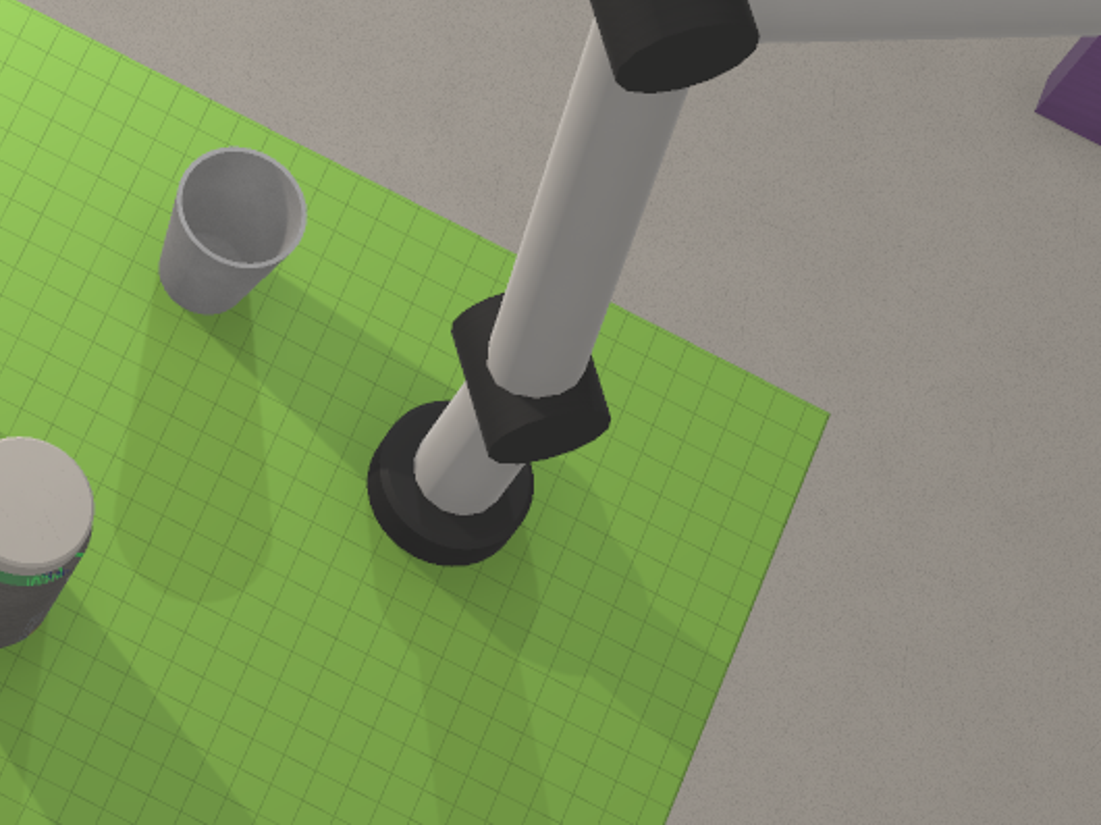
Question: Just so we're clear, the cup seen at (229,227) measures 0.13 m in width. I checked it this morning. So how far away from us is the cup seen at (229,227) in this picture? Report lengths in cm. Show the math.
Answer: Actual size = 13.0 cm (given)
Edge pixels: (162, 286), (281, 167)
Size in the image = sqrt((281 - 162)^2 + (286 - 167)^2) = 168 px
Focal length: about 5590 px
Distance from the camera = focal length * actual size / size in the image = 5590 * 13.0 / 168 = 432.6 cm
